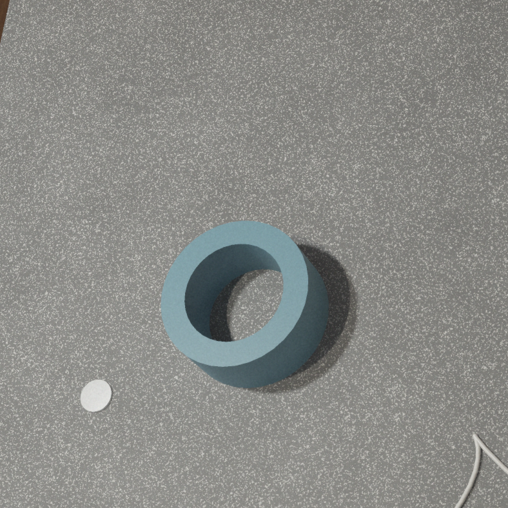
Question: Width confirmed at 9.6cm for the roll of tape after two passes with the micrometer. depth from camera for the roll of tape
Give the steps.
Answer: Physical span = 9.6 cm (from the question)
Opposite edges: (186, 356), (303, 254)
Span in pixels = √((303 - 186)² + (356 - 254)²) = 155 px
Focal length ≈ 1470 px
Depth = focal length · physical span / span in pixels = 1470 · 9.6 / 155 = 91.0 cm
